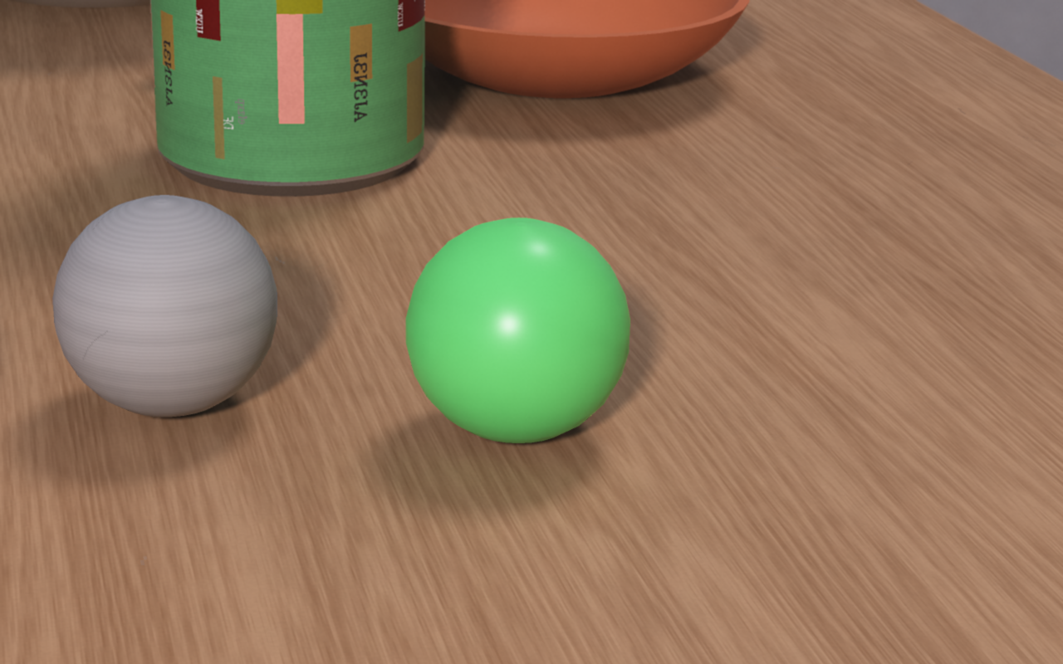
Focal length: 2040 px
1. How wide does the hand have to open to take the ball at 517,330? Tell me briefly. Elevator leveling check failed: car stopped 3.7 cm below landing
Probably around 3.9 cm.
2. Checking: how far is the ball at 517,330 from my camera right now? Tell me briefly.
I'd say 34.2 cm.
